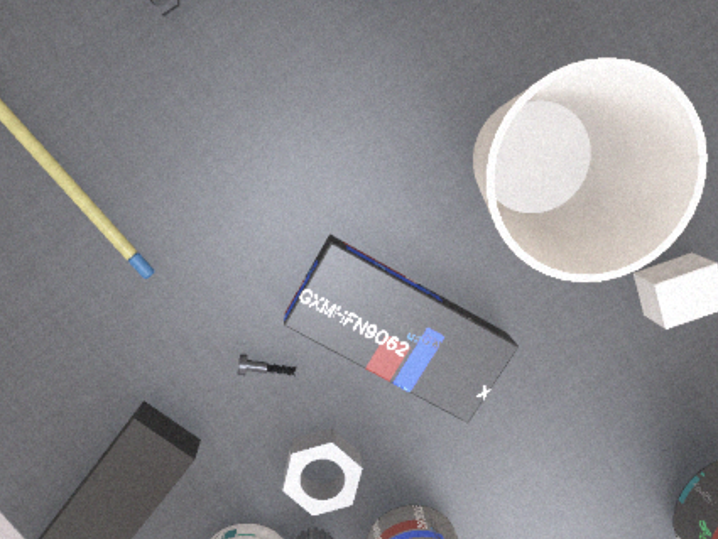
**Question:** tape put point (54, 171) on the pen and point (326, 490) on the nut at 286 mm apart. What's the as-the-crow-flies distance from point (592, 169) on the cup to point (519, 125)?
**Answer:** 55 mm

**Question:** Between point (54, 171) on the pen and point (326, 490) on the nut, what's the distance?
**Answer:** 286 mm

